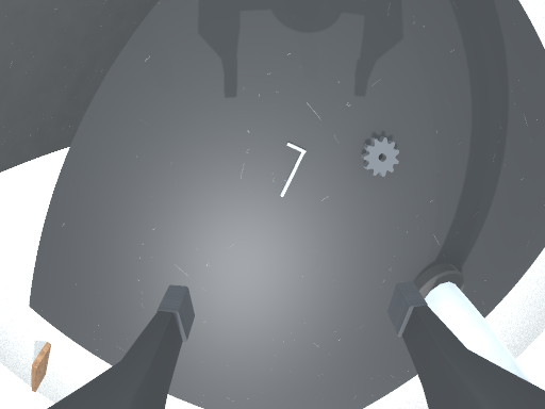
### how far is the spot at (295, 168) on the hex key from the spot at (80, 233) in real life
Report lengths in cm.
25.3

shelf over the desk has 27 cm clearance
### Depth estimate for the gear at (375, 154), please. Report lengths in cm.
22.9

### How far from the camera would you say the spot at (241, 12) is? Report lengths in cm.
18.5

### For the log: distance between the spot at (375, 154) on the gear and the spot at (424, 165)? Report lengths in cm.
6.4

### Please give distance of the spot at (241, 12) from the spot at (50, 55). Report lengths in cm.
51.2

